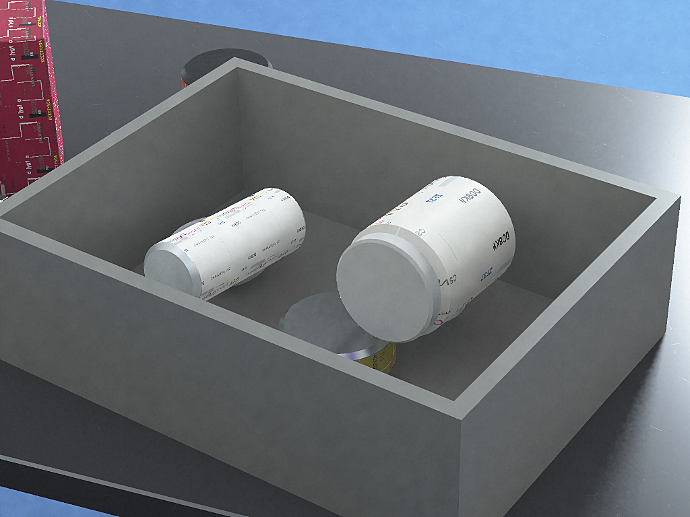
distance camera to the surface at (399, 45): 121 inches.
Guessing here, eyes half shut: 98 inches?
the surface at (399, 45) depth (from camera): 121 inches.
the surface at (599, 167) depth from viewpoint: 57 inches.
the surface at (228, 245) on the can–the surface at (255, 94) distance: 8 inches.
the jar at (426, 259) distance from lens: 44 inches.
